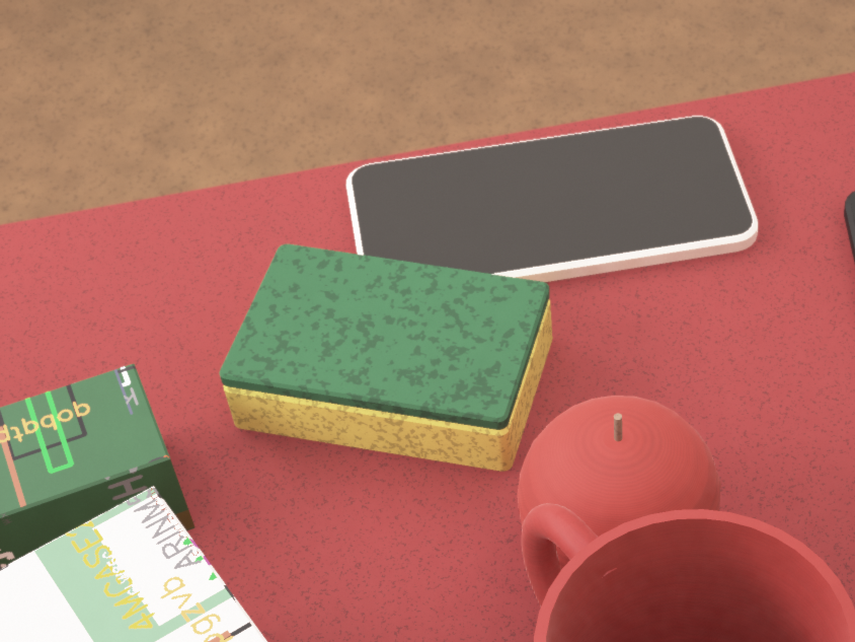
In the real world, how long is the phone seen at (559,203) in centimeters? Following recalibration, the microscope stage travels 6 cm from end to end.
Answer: 14.7
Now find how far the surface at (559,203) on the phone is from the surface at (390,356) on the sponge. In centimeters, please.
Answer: 11
